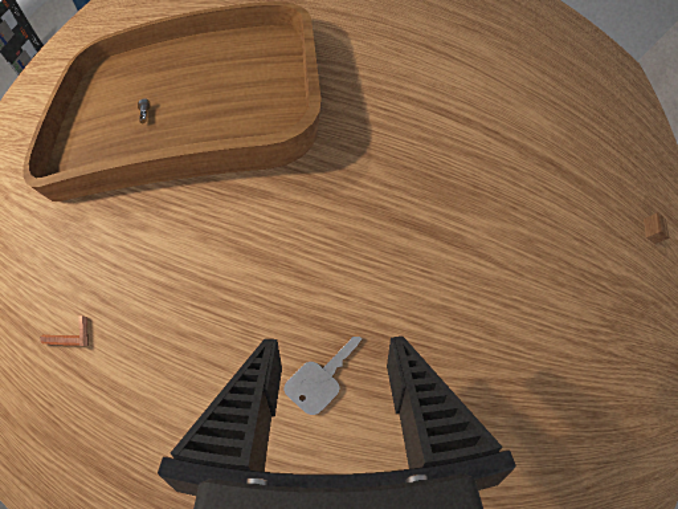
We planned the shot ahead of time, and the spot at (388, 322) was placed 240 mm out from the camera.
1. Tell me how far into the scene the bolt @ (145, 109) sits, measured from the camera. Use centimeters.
Measured from the camera, the bolt @ (145, 109) is 25.3 cm away.
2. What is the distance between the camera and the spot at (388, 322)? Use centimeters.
In camera coordinates, the spot at (388, 322) has a depth of 24 cm.
